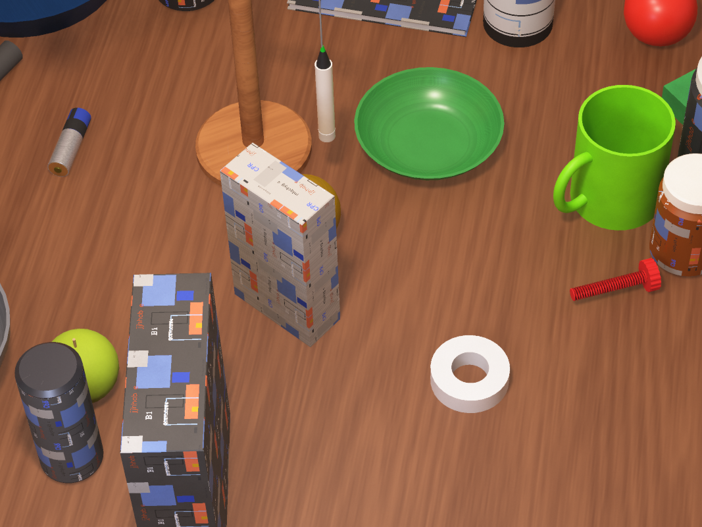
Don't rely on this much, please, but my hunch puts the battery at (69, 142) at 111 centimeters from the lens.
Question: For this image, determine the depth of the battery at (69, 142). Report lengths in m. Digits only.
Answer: 1.72

